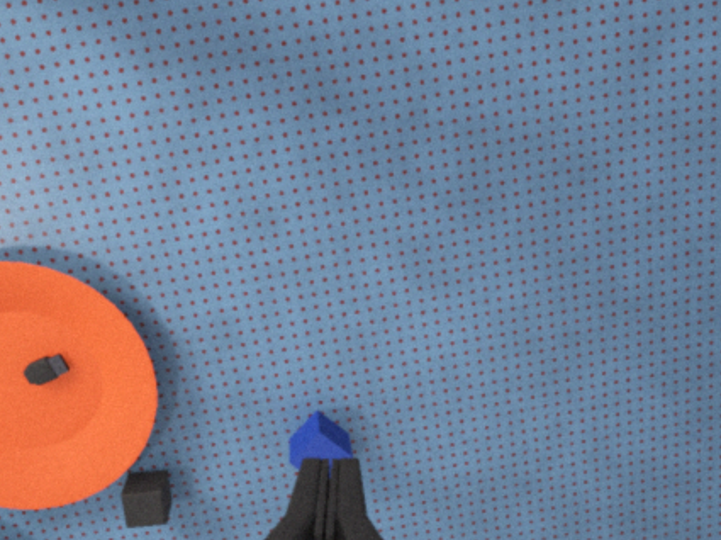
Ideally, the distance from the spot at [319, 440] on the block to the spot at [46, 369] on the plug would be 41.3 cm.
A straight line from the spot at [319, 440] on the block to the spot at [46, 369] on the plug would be 19.4 cm long.
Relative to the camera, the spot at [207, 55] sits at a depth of 42.7 cm.
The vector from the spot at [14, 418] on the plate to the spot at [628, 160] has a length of 46.6 cm.
